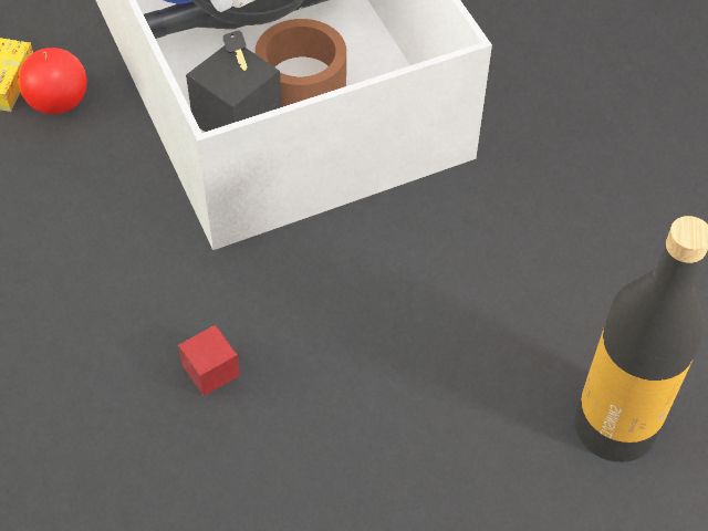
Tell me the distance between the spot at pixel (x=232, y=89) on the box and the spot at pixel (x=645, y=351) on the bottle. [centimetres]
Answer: approx. 52.7 centimetres
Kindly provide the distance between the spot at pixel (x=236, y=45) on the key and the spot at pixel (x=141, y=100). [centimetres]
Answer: approx. 14.5 centimetres
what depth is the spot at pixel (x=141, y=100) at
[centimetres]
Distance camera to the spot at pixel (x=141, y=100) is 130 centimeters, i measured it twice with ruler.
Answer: 130 centimetres
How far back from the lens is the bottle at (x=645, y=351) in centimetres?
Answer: approx. 92.3 centimetres
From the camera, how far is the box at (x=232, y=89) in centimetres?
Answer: approx. 120.7 centimetres
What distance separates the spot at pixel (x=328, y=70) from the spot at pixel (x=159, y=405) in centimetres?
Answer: approx. 39.1 centimetres
